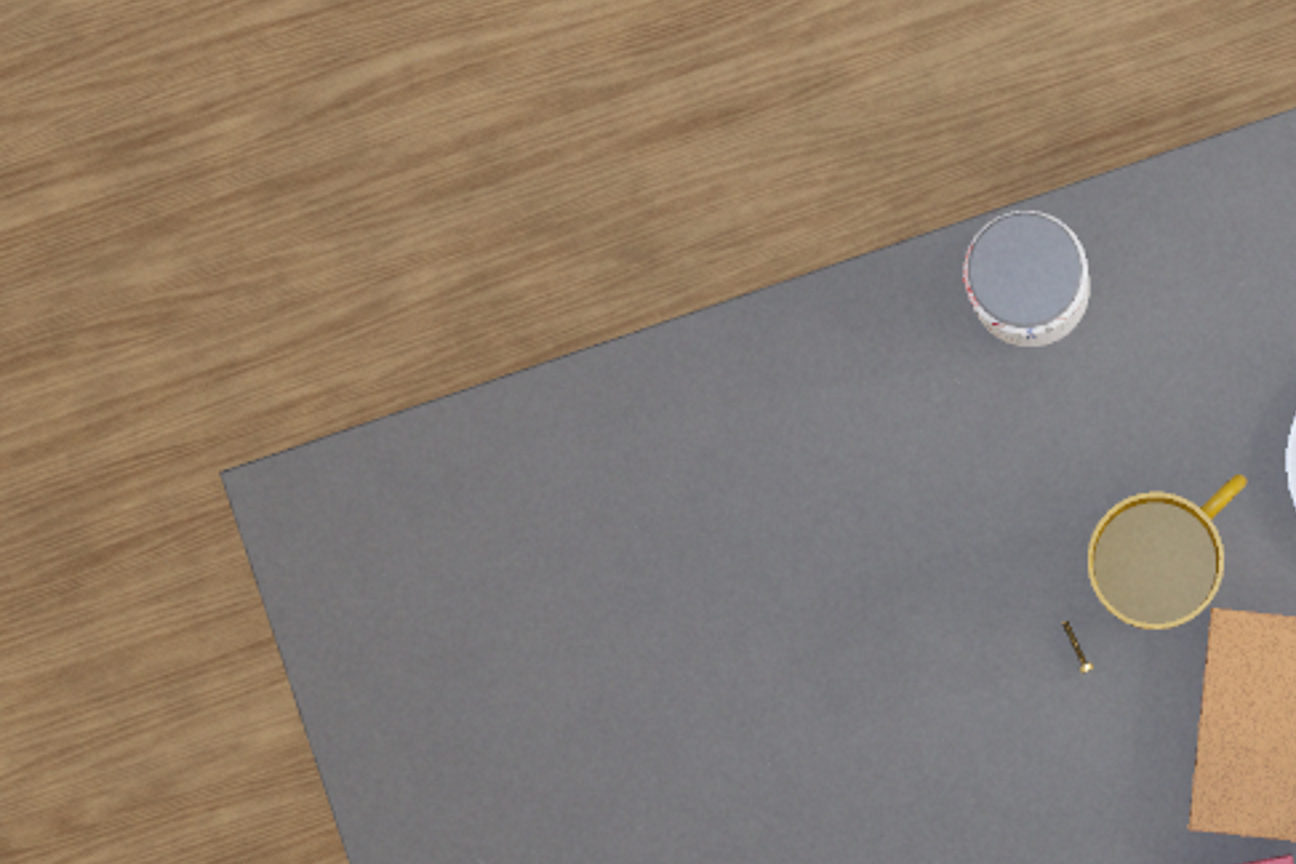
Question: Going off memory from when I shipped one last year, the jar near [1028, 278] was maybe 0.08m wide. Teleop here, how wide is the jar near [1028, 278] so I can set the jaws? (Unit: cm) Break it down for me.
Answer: Distance ≈ 245.4 cm
Edges: (973, 305), (1083, 251)
Apparent size = √((1083 - 973)² + (305 - 251)²) = 123 px
Focal length ≈ 3870 px
Physical size = distance · apparent size / focal length = 245.4 · 123 / 3870 = 7.8 cm
